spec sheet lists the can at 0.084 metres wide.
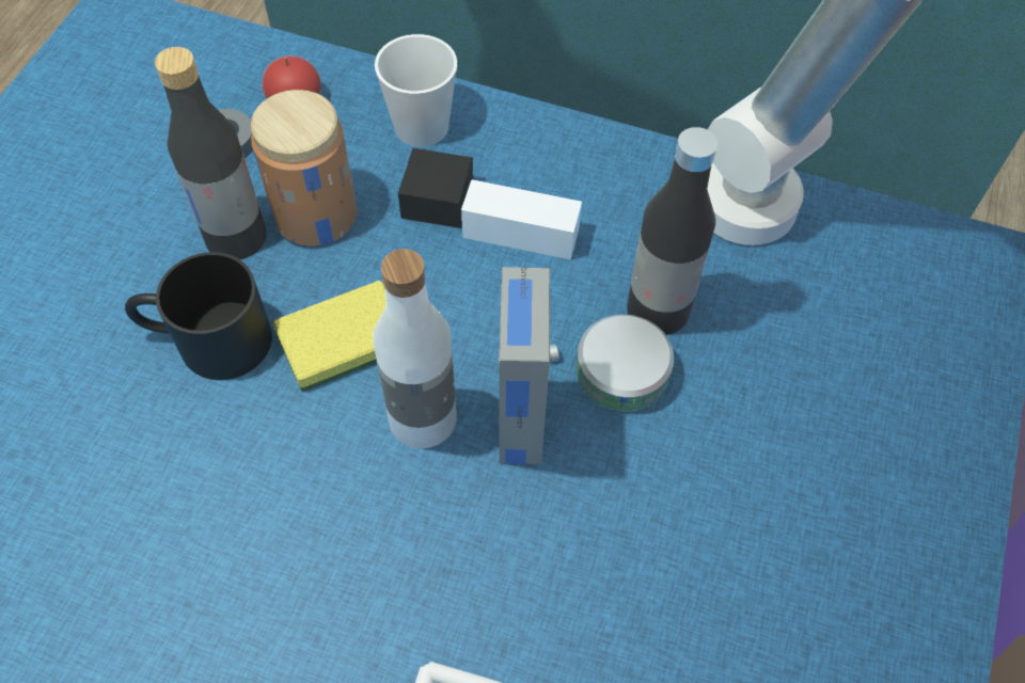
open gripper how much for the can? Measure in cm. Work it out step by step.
Real span = 8.4 cm (from the question)
There's nothing to calculate: the width is 8.4 cm.
